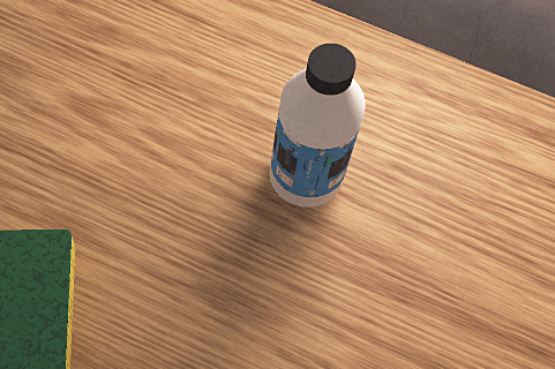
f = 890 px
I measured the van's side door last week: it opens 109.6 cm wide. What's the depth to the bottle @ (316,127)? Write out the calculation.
True size ≈ 5.3 cm
Opposite edges: (278, 113), (356, 135)
Size in the image = sqrt((356 - 278)^2 + (135 - 113)^2) = 81 px
Distance = focal length * true size / size in the image = 890 * 5.3 / 81 = 58.2 cm
